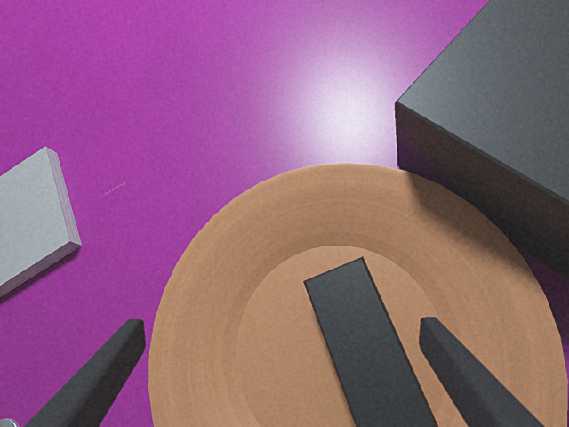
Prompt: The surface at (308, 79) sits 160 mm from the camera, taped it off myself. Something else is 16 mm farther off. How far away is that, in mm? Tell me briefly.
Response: It works out to 176 mm.

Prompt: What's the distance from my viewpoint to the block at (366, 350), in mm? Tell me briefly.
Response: 105 mm from the camera.

